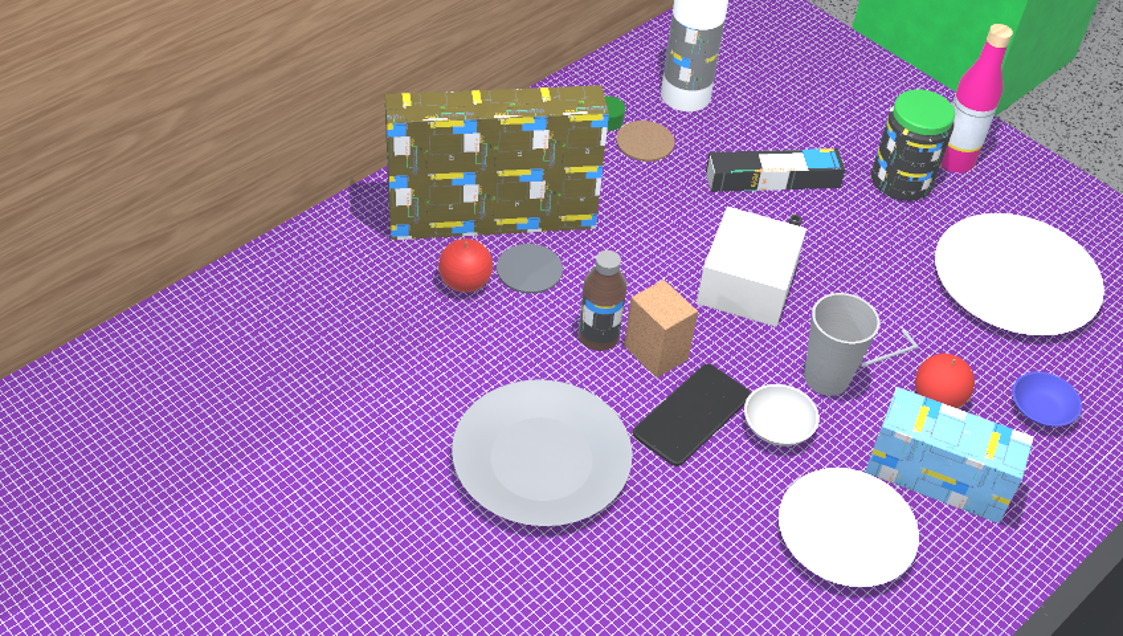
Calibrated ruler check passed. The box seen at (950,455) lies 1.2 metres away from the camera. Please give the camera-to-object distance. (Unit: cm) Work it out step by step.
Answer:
Depth = 120.0 cm (given)
So the depth is 120.0 cm.
